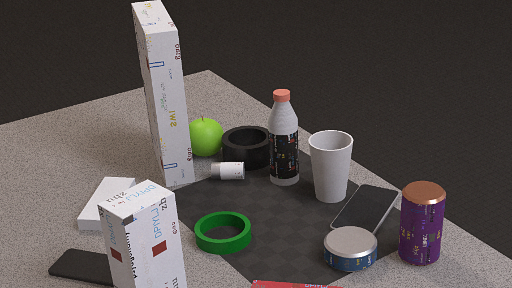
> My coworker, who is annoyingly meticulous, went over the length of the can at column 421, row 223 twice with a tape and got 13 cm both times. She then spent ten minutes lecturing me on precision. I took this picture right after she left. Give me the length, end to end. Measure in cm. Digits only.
13
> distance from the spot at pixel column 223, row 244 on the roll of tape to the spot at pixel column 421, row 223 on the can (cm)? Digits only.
31.1
